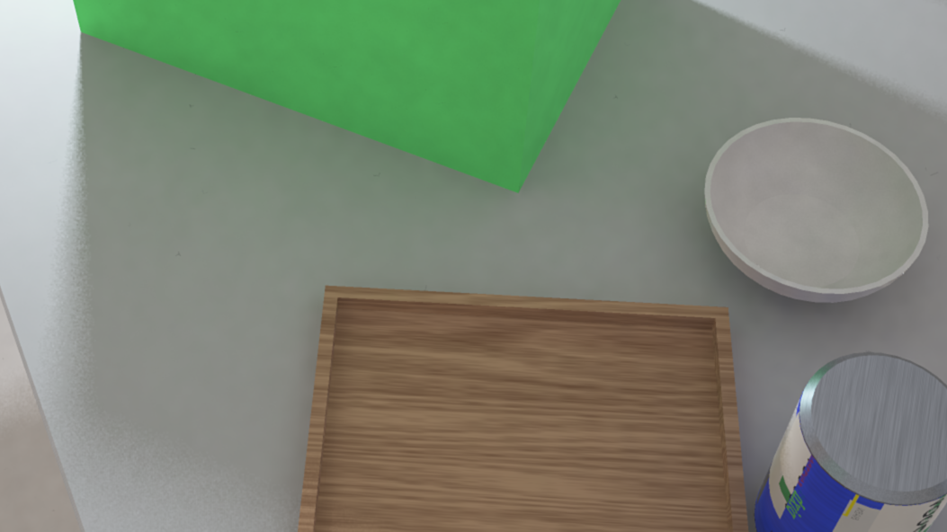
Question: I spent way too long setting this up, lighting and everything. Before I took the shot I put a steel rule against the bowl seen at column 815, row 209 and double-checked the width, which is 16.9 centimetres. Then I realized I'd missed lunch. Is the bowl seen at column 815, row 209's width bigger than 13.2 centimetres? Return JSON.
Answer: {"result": true}

